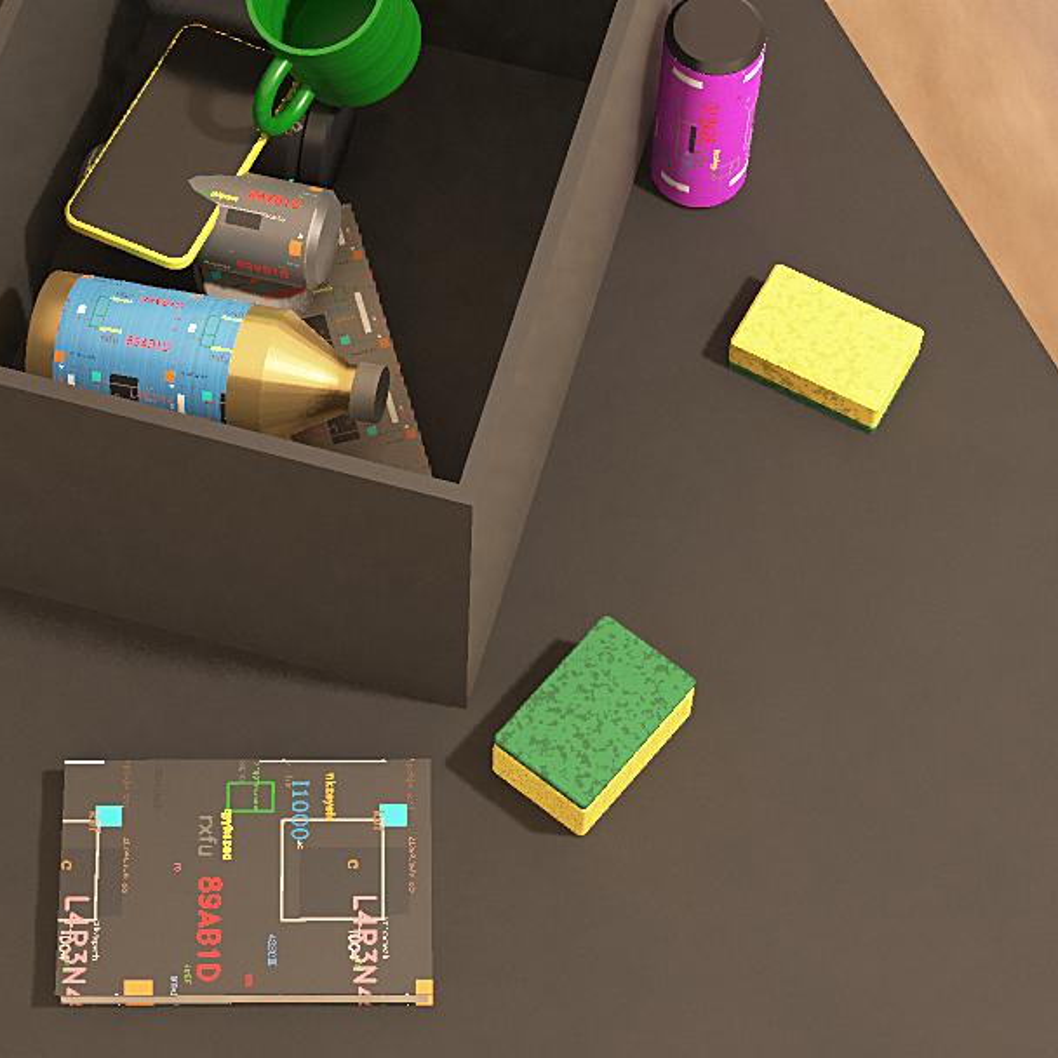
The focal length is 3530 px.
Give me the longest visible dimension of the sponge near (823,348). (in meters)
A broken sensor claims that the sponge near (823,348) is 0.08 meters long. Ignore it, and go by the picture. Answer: 0.09 meters
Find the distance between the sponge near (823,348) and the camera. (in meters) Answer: 1.87 meters
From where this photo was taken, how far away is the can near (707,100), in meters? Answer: 1.85 meters
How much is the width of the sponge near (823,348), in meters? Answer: 0.06 meters
